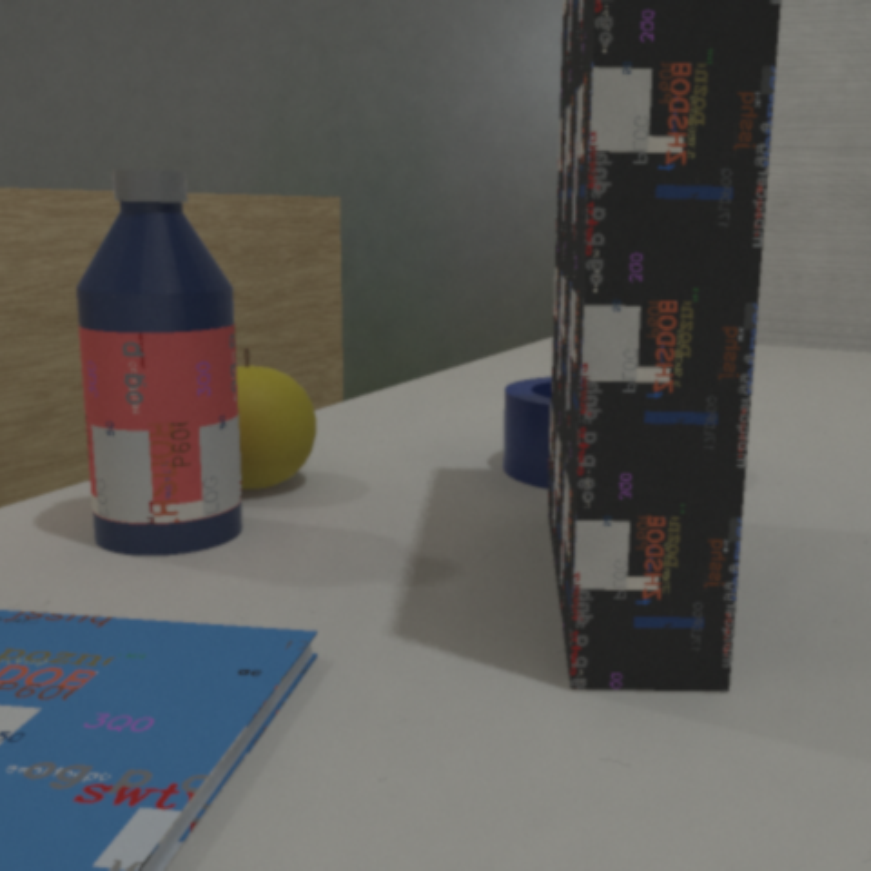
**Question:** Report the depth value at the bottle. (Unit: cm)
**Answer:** Looks like 42.6 centimetres.

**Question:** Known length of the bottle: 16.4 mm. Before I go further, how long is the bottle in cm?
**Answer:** 16.4 mm can't be right. It looks like about 16.4 centimetres.

